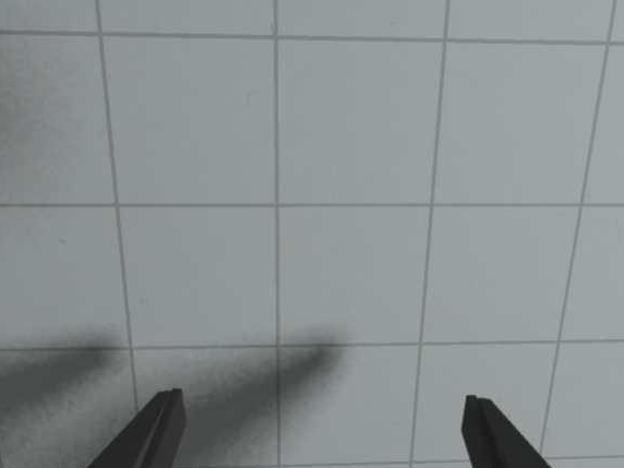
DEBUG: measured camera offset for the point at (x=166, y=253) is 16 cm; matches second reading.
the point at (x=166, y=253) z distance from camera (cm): 16
